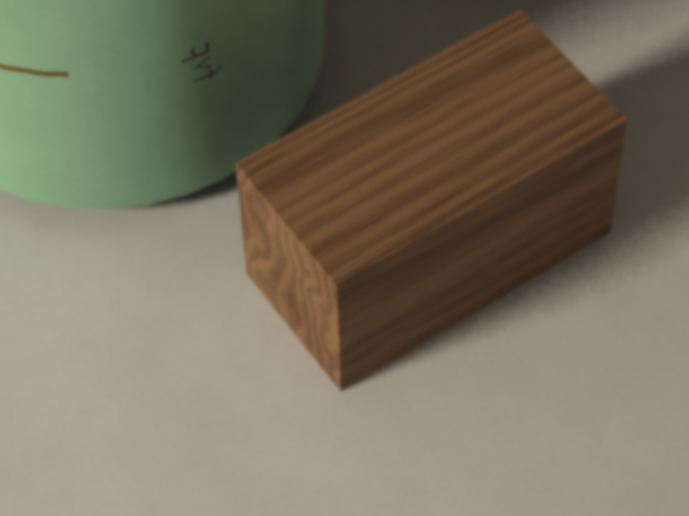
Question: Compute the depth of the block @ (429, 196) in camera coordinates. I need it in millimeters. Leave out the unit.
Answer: 397

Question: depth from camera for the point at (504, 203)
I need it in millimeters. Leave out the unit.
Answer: 401

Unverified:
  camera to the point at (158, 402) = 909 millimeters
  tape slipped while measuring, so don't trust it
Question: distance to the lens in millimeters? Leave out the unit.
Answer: 415

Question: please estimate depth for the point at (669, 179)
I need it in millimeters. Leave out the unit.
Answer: 443

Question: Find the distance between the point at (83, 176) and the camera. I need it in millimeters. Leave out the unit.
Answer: 426

